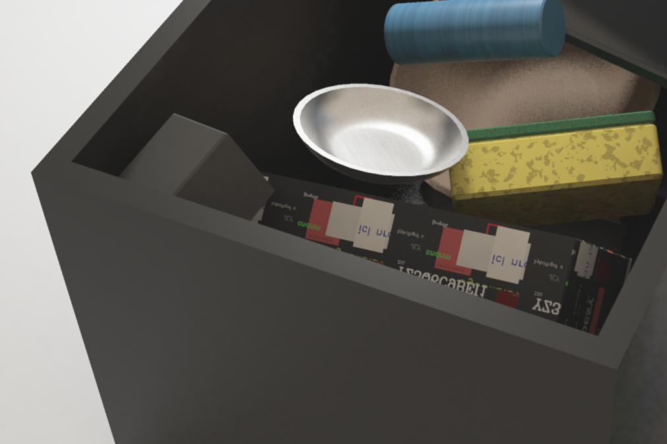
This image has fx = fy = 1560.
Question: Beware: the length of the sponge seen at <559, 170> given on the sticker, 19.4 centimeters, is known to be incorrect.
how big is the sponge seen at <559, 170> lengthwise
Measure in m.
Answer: Along its longest axis, the sponge seen at <559, 170> measures 0.101 m.

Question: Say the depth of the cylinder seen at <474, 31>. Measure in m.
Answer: Relative to the camera, the cylinder seen at <474, 31> sits at a depth of 0.786 m.

